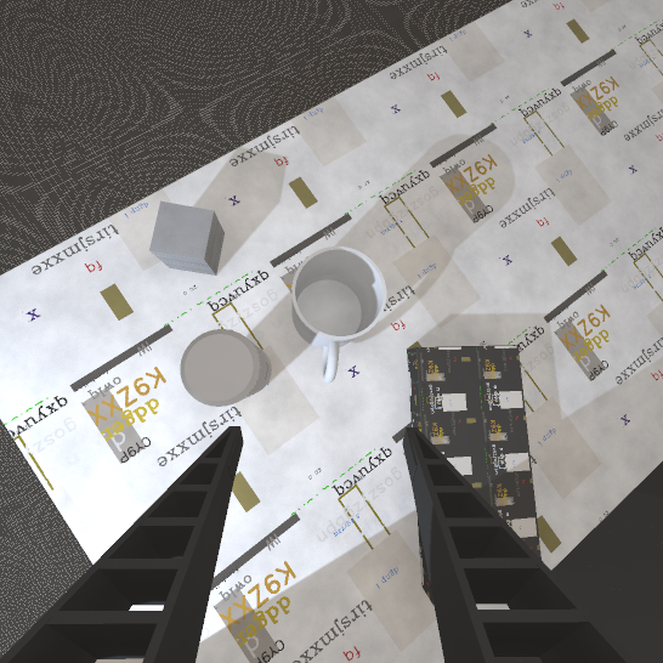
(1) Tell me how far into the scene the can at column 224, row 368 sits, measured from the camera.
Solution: 21.7 cm
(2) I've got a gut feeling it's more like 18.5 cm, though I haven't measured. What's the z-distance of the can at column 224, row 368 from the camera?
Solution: 21.7 cm
